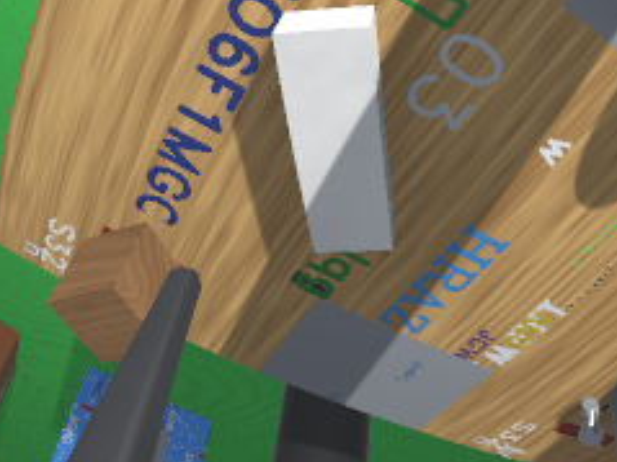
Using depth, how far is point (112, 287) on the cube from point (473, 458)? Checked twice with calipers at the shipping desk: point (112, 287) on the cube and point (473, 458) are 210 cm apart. Straight-line distance, point (112, 287) on the cube to point (473, 458): 210 cm.
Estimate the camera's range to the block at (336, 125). The camera sees the block at (336, 125) at a depth of 23 cm.
